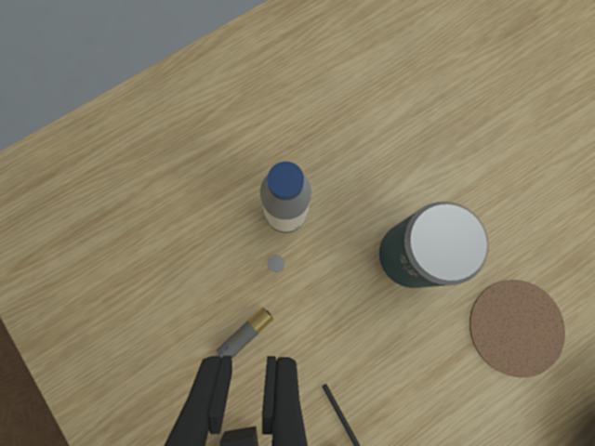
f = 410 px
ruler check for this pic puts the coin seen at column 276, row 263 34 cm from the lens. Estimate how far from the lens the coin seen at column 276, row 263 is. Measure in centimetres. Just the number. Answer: 34
